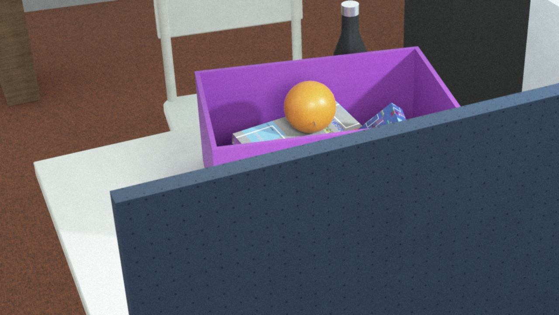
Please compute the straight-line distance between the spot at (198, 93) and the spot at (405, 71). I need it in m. 0.36 m
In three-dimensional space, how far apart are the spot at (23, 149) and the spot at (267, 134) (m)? 2.22 m
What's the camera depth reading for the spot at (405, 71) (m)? 1.68 m
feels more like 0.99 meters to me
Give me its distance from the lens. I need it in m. 1.68 m
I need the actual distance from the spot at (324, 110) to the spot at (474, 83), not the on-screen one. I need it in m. 2.1 m
